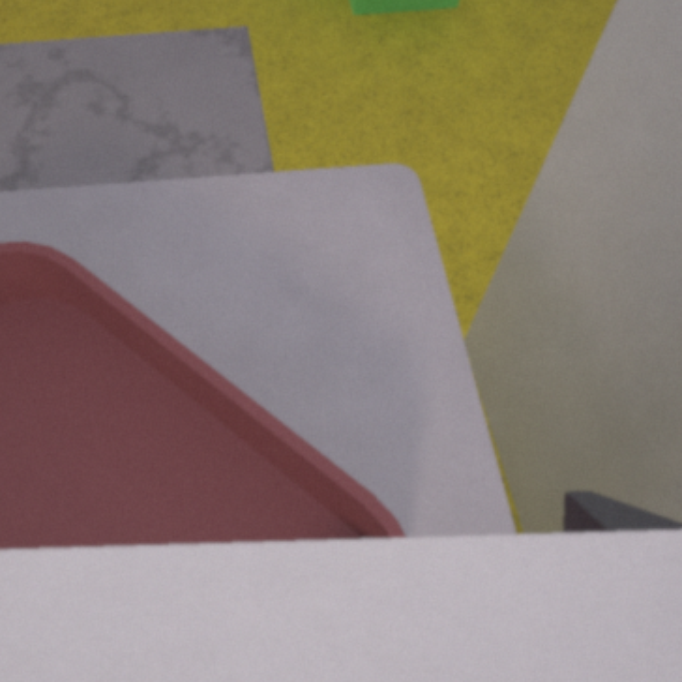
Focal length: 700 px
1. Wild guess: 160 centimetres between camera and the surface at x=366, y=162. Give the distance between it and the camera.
Somewhere near 141 centimetres.
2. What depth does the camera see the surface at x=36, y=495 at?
Roughly 37.8 centimetres.
